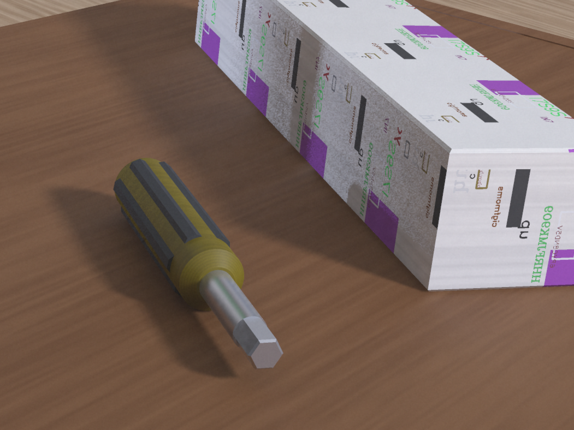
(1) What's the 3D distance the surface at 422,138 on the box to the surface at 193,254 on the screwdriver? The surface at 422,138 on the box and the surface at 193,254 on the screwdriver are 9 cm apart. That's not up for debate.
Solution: 9 cm
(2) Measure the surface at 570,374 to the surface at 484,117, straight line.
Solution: about 10.1 cm
